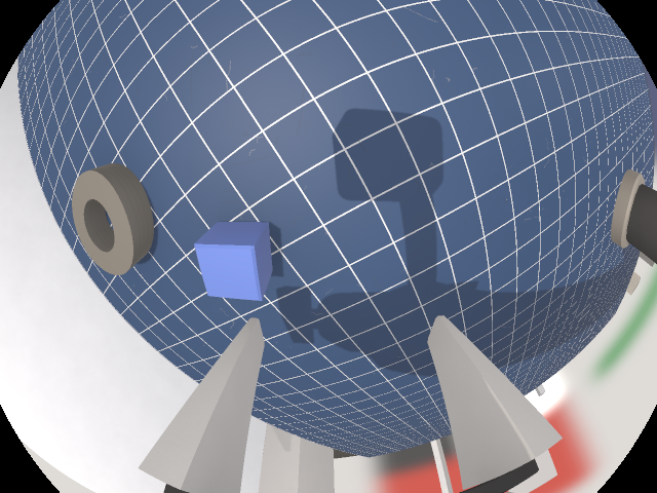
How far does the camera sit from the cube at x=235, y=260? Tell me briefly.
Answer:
Close to 80 millimetres.
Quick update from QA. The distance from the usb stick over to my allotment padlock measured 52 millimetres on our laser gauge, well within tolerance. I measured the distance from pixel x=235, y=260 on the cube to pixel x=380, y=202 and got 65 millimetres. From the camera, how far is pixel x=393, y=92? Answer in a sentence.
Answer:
It's 75 millimetres away.
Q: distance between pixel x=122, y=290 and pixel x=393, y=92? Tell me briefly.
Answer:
Straight line: 214 millimetres.
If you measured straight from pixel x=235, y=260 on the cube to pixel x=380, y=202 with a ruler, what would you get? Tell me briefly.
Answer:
From what you told me, 65 millimetres.
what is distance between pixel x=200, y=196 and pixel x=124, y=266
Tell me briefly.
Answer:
63 millimetres
